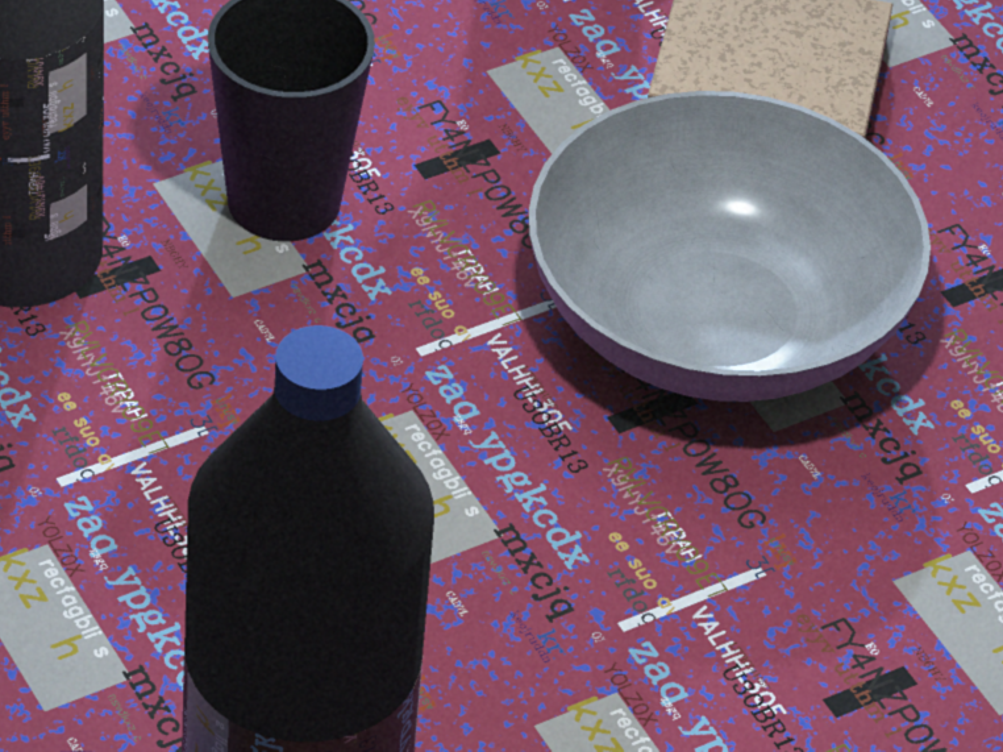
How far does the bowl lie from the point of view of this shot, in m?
I'd estimate 1.95 m.

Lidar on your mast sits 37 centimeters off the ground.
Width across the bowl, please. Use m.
It measures about 0.18 m.

